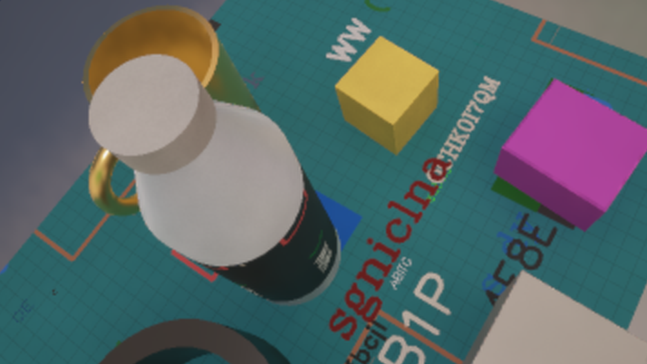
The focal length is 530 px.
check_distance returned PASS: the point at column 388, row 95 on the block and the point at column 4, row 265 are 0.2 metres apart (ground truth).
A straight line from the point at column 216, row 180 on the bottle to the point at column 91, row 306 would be 0.155 metres long.
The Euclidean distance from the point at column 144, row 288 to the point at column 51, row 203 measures 0.071 metres.
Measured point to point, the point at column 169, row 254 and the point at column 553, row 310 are 0.166 metres apart.
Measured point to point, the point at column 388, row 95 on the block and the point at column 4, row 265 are 0.2 metres apart.
